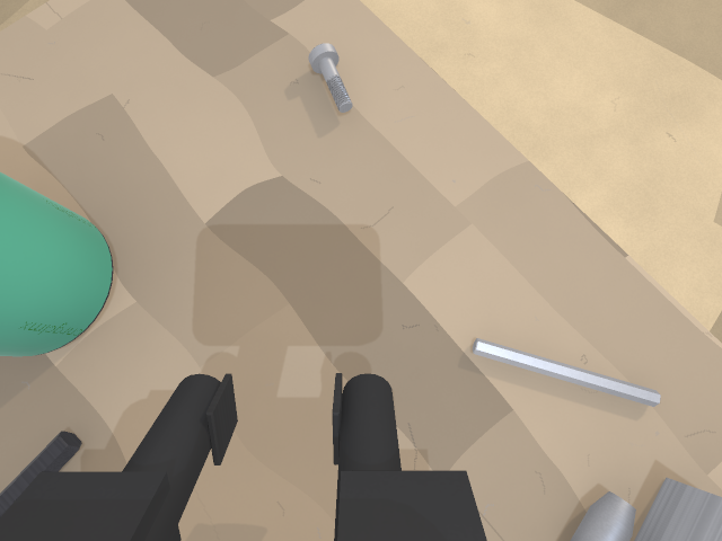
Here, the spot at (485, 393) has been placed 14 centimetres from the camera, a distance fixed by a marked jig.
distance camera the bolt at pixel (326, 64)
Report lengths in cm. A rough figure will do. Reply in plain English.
The depth is 16 centimetres.
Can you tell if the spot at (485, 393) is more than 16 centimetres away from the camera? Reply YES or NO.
NO
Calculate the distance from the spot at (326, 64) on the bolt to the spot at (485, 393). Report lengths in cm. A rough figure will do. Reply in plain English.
13 centimetres
